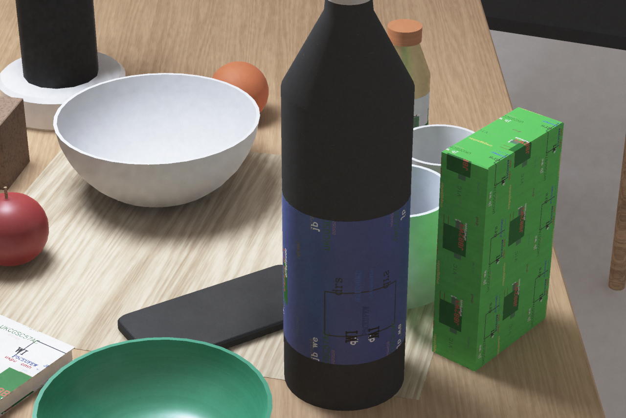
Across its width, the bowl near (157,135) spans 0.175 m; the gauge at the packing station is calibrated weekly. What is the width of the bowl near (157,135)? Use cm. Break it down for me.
Real size = 17.5 cm (from the question)
No estimate is needed, so the answer is 17.5 cm.
